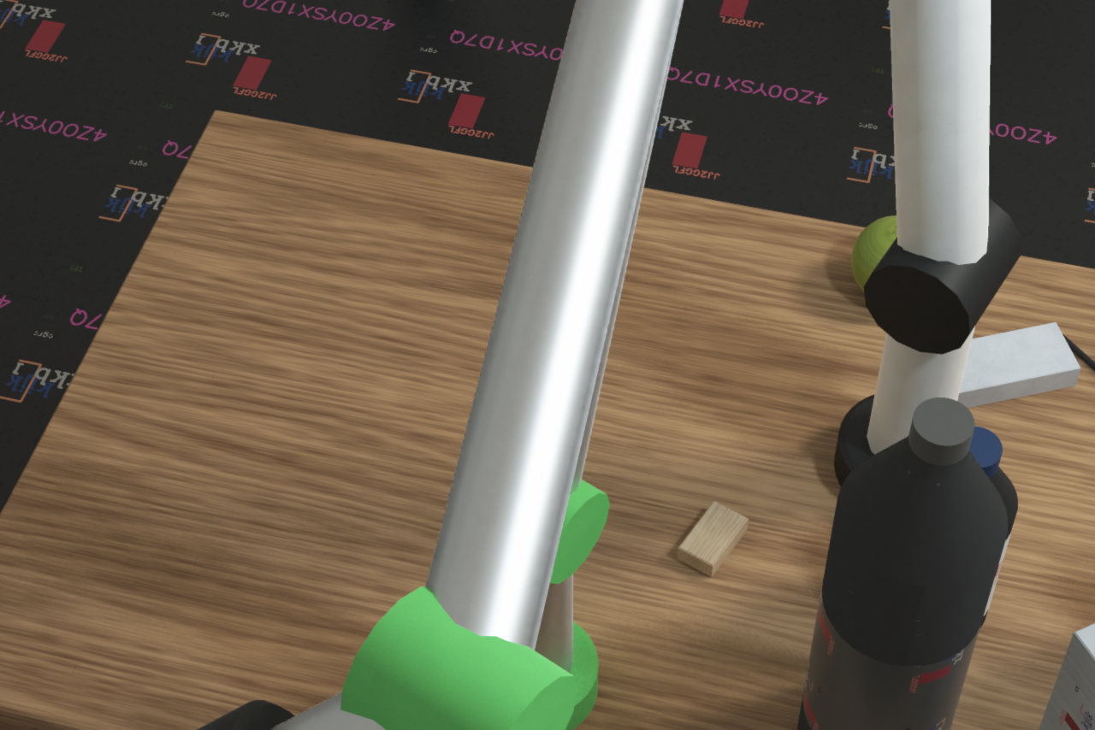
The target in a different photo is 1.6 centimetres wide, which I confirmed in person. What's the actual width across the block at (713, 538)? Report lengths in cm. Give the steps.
Distance from the camera: about 130.1 cm
Edges: (695, 525), (729, 551)
Size in pixels = sqrt((729 - 695)^2 + (551 - 525)^2) = 43 px
Focal length: about 2020 px
Physical size = distance from the camera * size in pixels / focal length = 130.1 * 43 / 2020 = 2.8 cm
